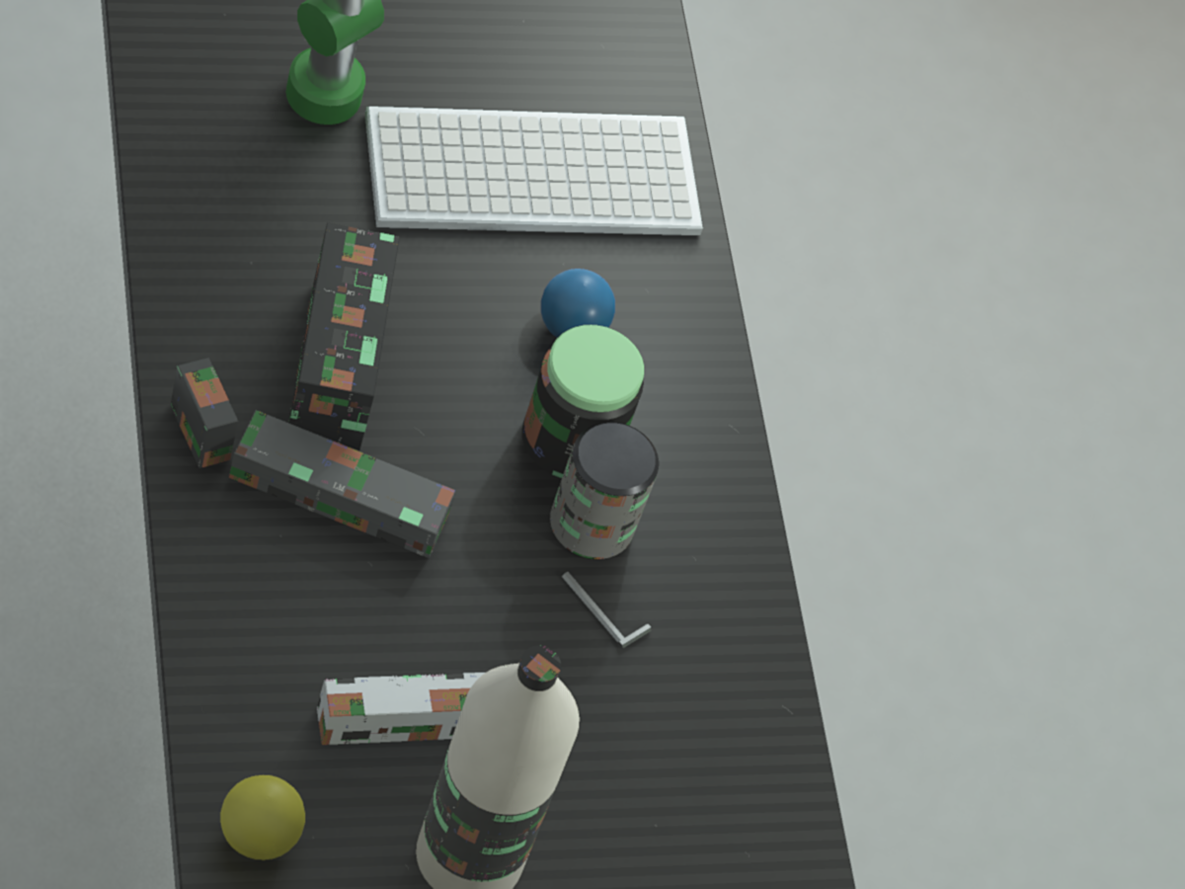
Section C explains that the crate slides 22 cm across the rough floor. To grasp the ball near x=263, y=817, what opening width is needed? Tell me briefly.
Something like 7 cm.
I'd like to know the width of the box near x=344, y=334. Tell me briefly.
7 cm
